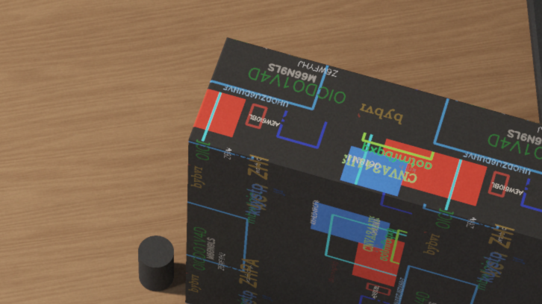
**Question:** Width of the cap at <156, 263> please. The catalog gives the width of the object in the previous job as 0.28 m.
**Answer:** 0.018 m

